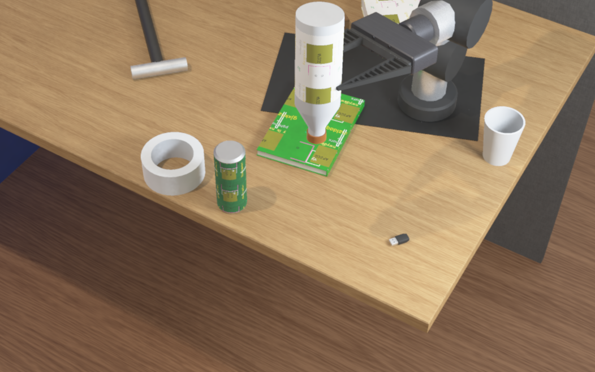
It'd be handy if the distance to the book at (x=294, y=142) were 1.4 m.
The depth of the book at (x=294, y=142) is 1.81 m.
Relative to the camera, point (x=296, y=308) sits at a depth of 2.65 m.
